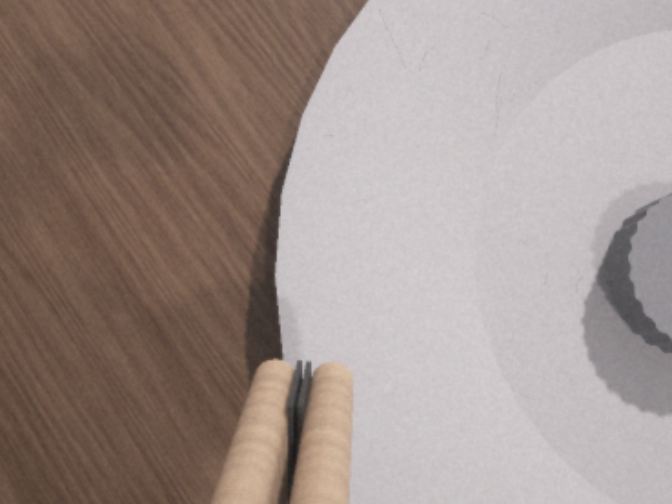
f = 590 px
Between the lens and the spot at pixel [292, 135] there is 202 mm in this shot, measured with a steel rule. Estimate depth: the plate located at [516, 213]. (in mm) 192 mm
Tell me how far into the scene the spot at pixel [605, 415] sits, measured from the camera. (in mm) 180 mm
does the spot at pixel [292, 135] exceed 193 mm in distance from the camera yes
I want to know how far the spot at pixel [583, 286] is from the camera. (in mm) 187 mm
